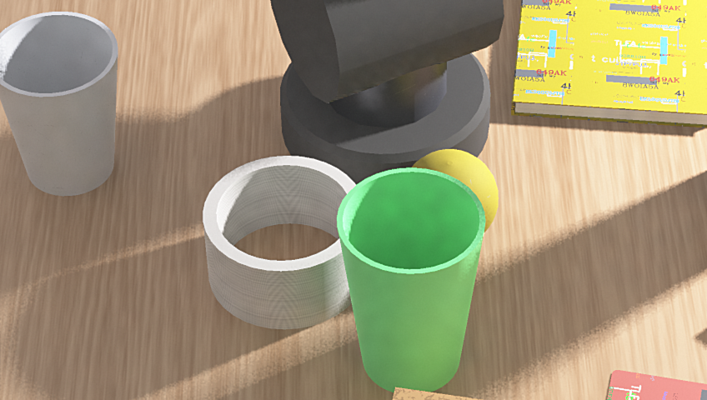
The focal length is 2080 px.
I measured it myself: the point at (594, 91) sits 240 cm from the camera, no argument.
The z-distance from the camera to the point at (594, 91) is 240 cm.
